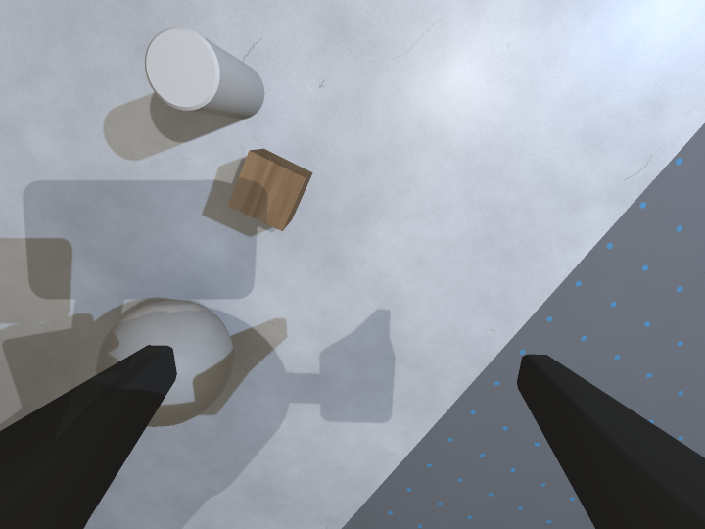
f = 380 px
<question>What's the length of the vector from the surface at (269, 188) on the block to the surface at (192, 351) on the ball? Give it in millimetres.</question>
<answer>Roughly 87 mm.</answer>
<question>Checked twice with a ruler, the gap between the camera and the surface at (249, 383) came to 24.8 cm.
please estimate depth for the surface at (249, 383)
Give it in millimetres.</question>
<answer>Depth: 248 mm.</answer>
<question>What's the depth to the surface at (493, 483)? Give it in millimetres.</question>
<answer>It's 272 mm away.</answer>
